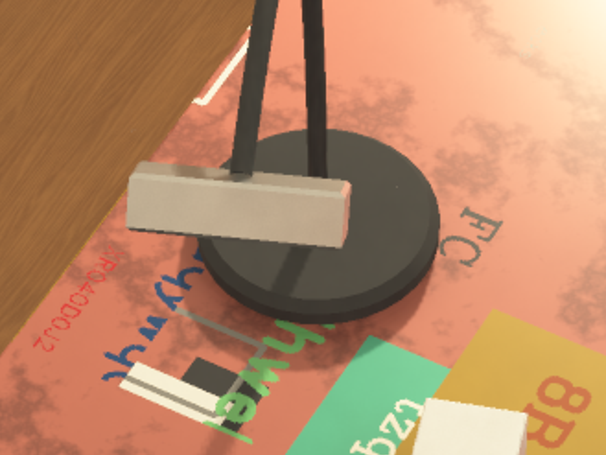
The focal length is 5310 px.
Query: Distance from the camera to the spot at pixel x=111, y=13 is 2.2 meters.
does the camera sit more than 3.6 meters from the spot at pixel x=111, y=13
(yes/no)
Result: no
